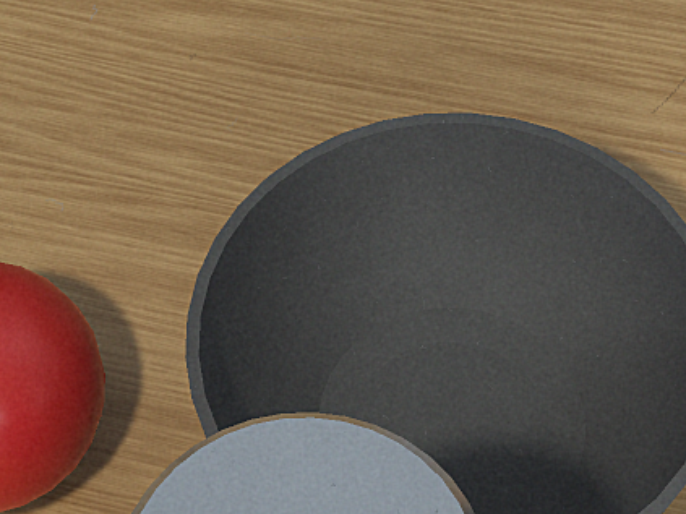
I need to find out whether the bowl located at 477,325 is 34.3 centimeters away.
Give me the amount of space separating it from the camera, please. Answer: About 46.5 centimeters from the camera.
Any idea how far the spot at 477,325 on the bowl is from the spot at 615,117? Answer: Straight line: 7.8 centimeters.
